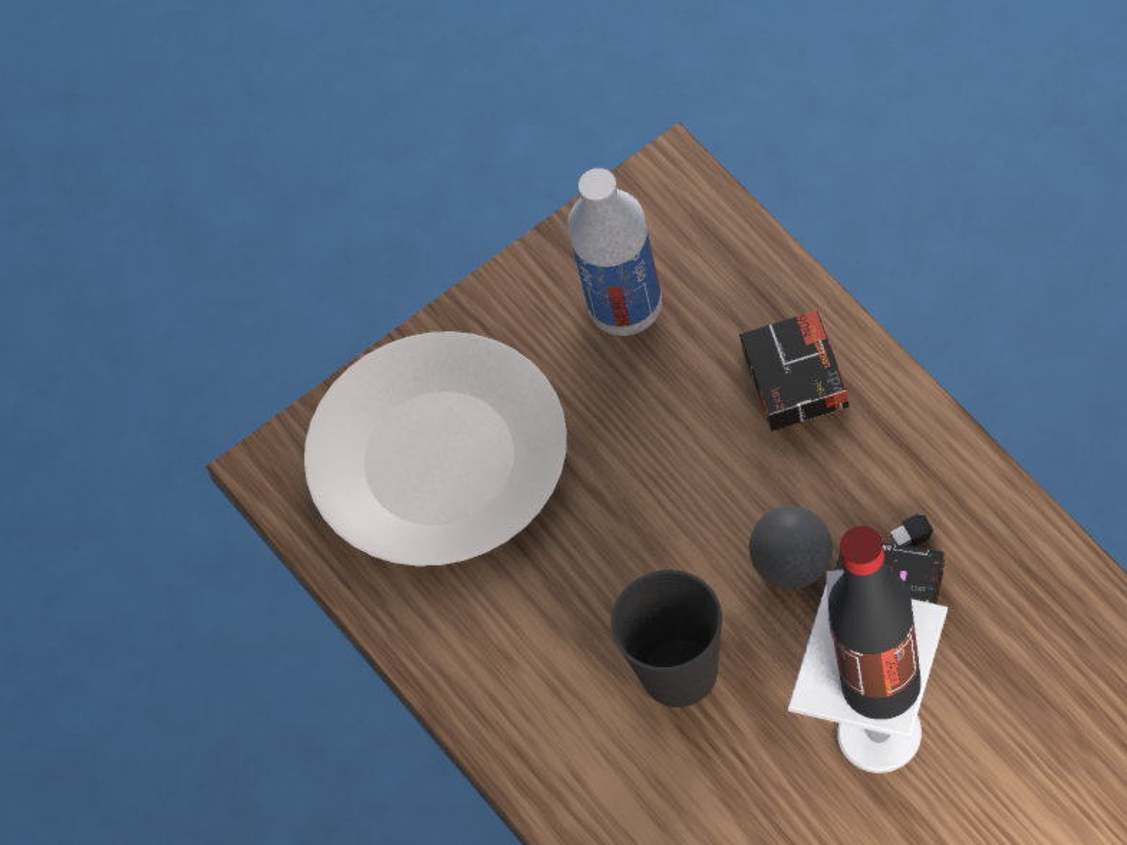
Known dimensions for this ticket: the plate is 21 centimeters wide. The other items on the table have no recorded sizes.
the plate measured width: 21 centimeters
